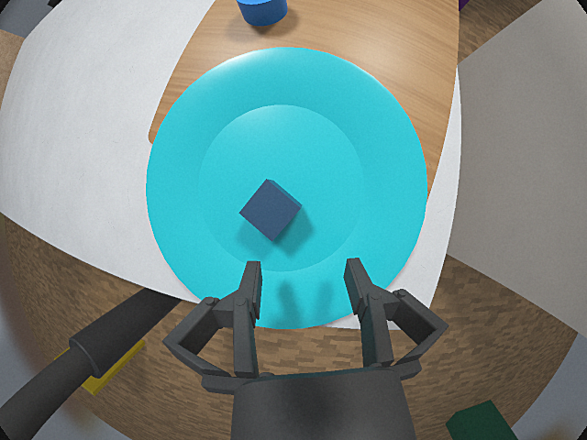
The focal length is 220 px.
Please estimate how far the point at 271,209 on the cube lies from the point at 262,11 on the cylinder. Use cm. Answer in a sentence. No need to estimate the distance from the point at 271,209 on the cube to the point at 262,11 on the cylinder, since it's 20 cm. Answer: The straight-line distance between the point at 271,209 on the cube and the point at 262,11 on the cylinder is 20 cm.
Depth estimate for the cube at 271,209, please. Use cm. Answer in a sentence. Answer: Seen from the camera, the cube at 271,209 lies at a depth of 16.5 cm.
